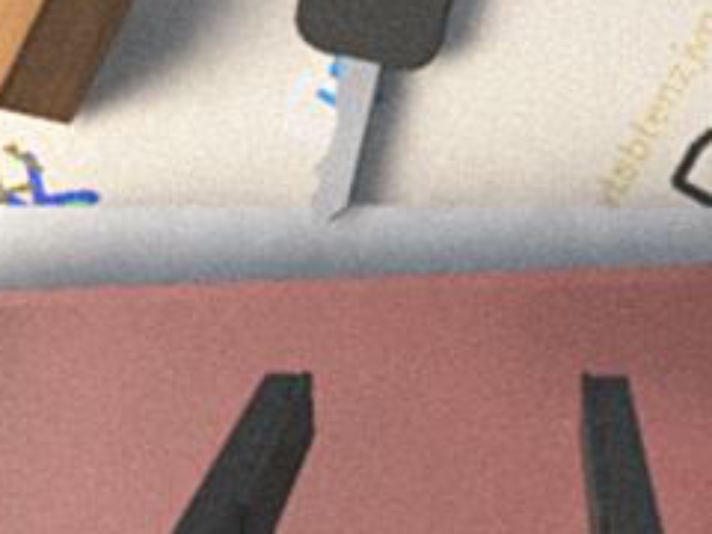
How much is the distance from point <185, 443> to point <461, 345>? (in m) 0.048 meters
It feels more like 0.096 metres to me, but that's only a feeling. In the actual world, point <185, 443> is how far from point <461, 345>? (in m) 0.048 meters
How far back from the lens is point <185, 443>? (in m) 0.168 meters
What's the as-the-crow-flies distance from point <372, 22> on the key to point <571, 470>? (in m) 0.077 meters
